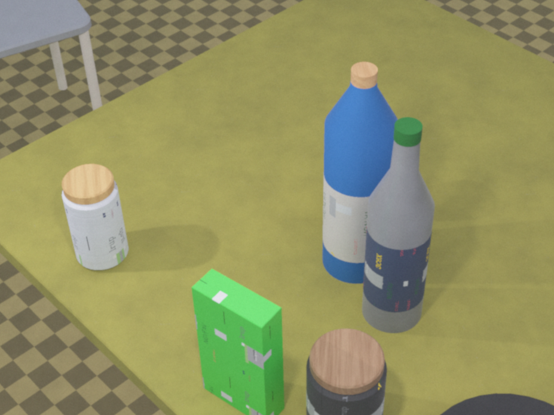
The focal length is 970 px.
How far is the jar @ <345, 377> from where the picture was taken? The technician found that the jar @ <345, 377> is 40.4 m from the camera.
40.4 m can't be right. It looks like about 40.4 inches.

